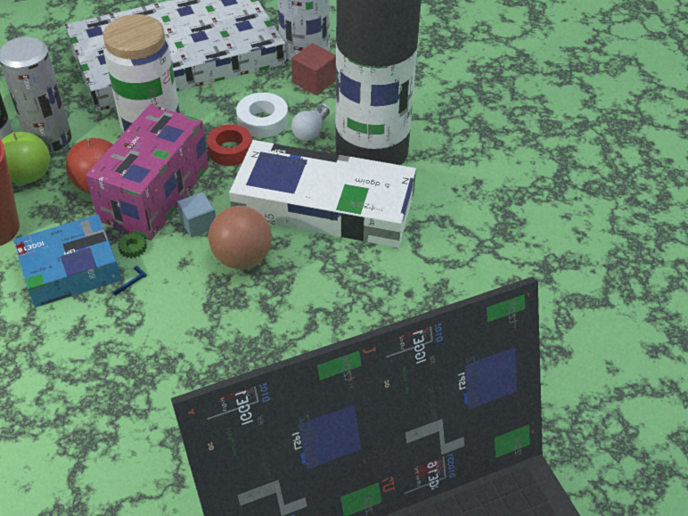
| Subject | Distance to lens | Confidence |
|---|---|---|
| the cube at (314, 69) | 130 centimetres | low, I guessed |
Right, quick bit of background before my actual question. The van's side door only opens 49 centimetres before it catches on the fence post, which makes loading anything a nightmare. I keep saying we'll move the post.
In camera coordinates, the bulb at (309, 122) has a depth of 109.8 centimetres.
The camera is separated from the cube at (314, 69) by 115 centimetres.
